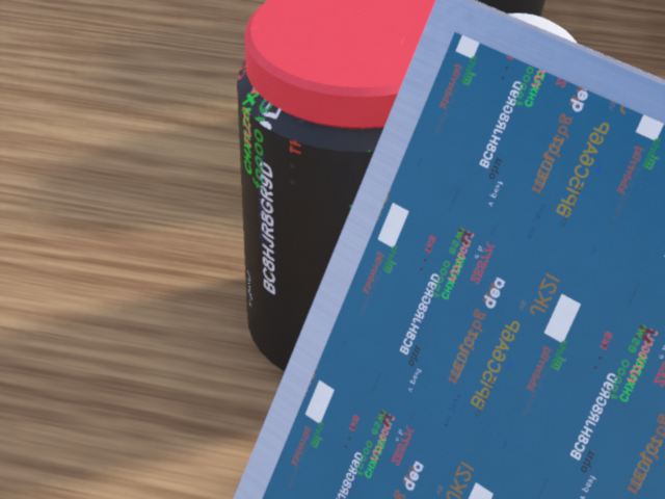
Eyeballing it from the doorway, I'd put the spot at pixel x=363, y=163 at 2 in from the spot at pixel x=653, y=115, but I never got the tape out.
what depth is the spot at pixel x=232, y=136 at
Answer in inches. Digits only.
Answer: 23.4
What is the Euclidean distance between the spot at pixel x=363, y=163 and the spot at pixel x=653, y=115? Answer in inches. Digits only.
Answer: 4.7
